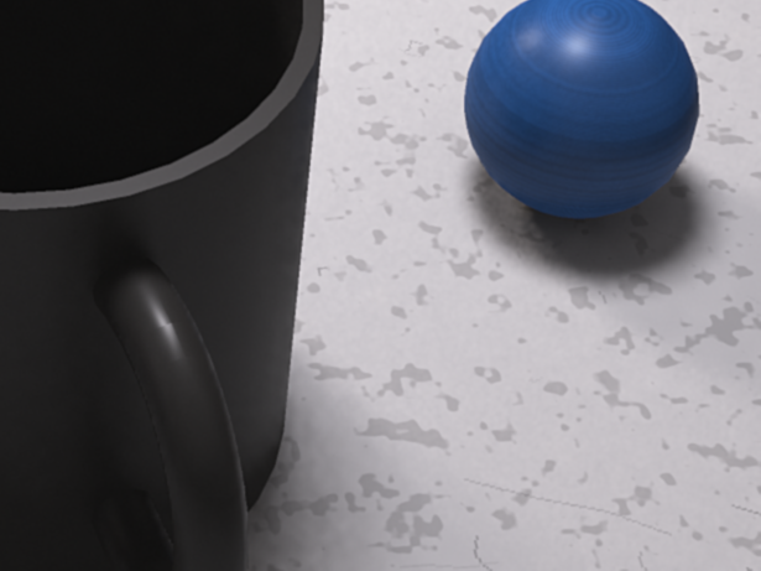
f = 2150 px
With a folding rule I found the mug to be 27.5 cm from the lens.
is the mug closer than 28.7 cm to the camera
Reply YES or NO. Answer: YES
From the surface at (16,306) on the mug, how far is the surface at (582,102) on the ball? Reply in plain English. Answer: Going straight from the surface at (16,306) on the mug to the surface at (582,102) on the ball covers 12.4 cm.
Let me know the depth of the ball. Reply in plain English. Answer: The ball has a depth from the camera of 35.7 cm.
